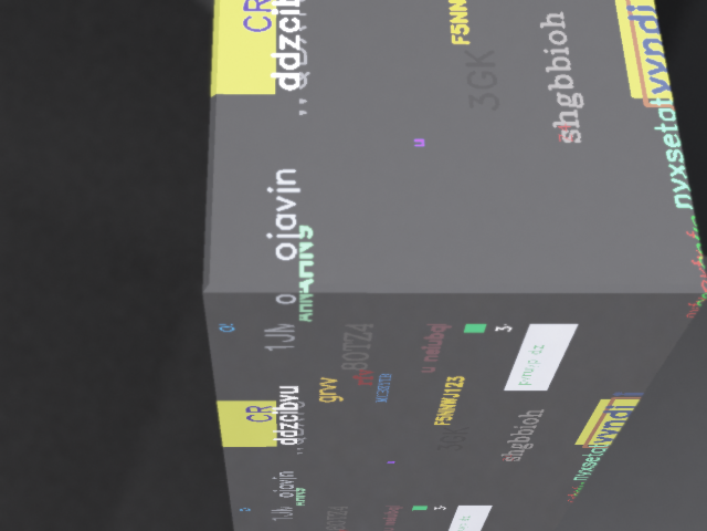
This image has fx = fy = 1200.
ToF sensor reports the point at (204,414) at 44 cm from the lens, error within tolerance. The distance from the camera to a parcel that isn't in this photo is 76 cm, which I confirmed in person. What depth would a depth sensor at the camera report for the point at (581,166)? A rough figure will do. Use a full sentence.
The distance from the camera to the point at (581,166) is 16 cm.
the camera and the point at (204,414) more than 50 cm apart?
No
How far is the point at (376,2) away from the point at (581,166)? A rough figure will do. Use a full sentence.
Taking depth into account, the point at (376,2) and the point at (581,166) are 4 cm apart.
